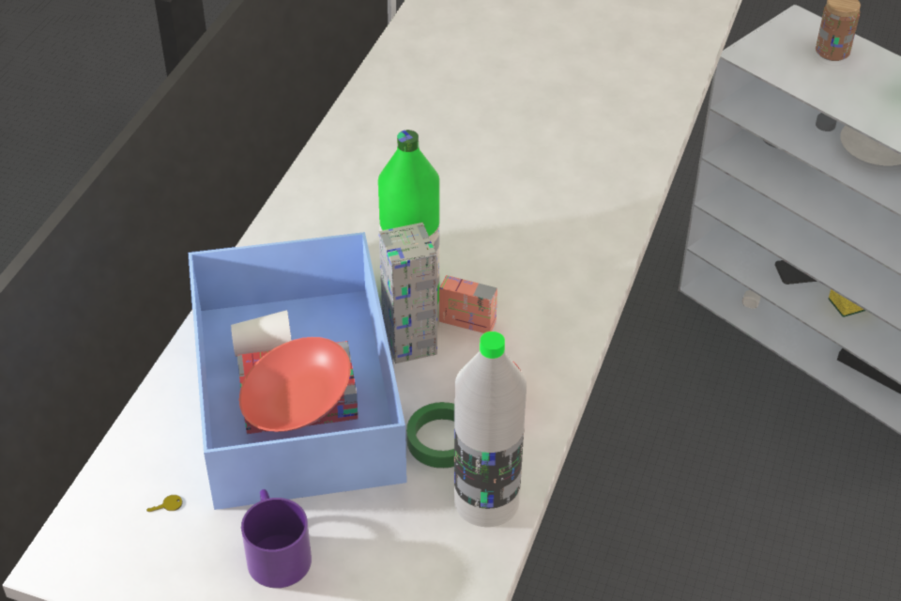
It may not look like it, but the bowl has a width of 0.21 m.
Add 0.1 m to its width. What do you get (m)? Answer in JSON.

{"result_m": 0.31}

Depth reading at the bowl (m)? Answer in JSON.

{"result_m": 2.55}

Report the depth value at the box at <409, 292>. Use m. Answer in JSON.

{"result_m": 2.6}

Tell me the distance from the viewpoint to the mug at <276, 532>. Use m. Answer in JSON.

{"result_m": 2.43}

